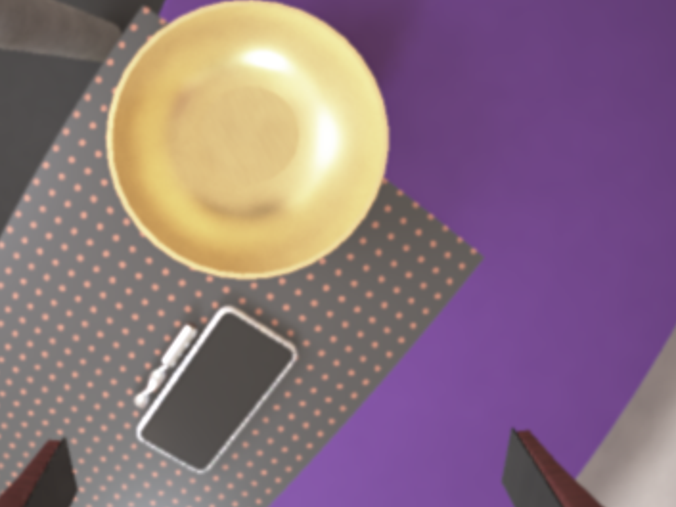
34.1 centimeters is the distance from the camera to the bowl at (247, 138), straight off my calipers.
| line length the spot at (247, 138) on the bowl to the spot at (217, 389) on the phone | 16.3 centimeters. |
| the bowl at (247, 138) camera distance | 34.1 centimeters. |
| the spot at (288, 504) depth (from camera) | 41.8 centimeters. |
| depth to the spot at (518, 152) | 36.5 centimeters. |
